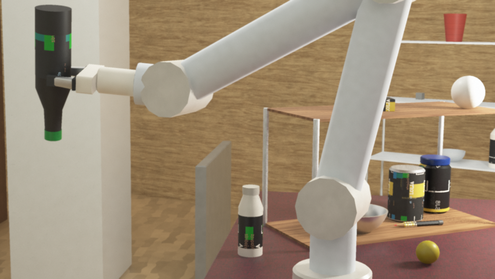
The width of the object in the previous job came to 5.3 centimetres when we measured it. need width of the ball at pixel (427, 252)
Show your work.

Distance from the camera ≈ 130.1 cm
Endpoints: (415, 252), (439, 252)
Apparent span = 439 − 415 = 24 px
Focal length ≈ 760 px
Actual span = distance from the camera × apparent span ÷ focal length = 130.1 × 24 ÷ 760 = 4.1 cm
